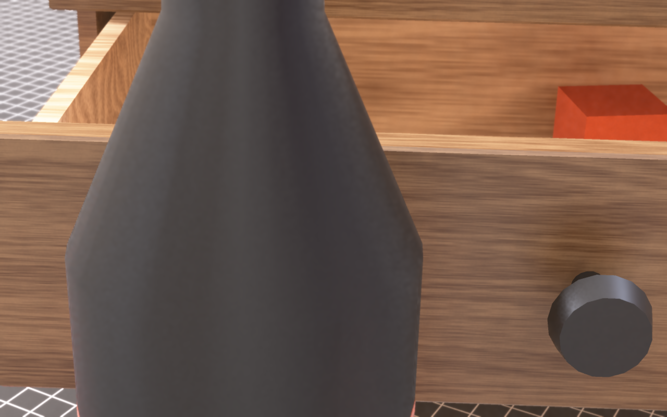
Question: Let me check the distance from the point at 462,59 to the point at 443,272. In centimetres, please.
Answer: 21.6 cm

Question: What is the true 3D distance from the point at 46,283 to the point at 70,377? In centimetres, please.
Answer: 3.2 cm

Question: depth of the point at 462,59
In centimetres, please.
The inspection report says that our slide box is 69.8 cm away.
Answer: 52.7 cm

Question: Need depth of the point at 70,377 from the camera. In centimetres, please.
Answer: 34.9 cm

